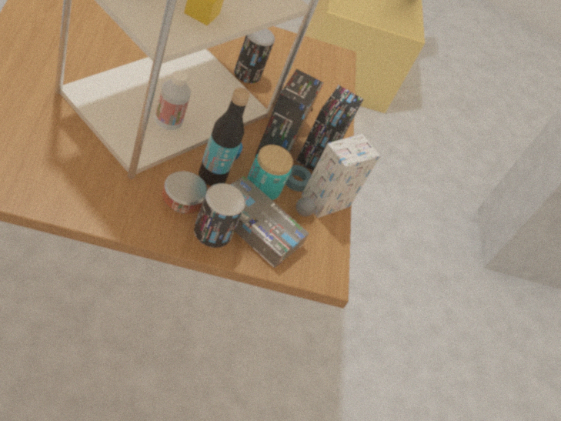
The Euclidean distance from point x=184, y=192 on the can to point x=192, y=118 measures 0.2 m.
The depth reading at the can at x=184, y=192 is 1.4 m.
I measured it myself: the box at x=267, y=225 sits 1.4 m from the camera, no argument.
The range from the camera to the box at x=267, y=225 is 1.4 m.
